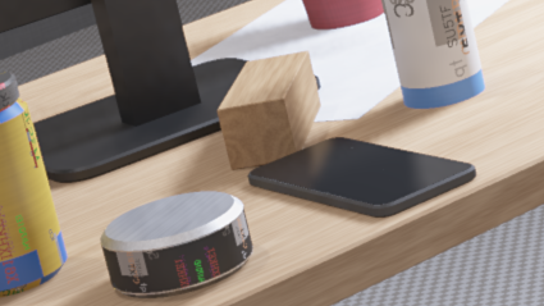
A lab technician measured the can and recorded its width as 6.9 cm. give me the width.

6.9 cm

